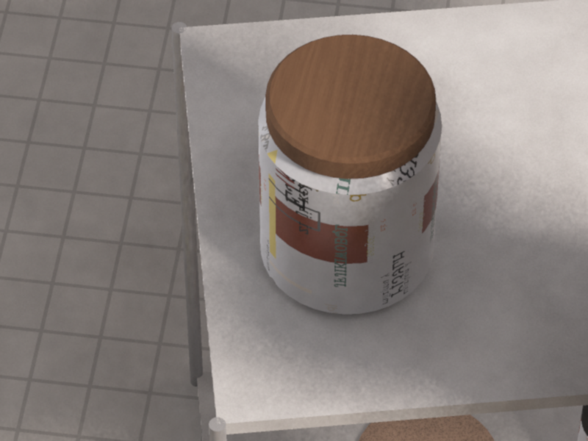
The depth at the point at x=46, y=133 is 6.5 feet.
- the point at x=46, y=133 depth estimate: 6.5 feet
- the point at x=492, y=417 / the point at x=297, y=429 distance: 0.4 feet
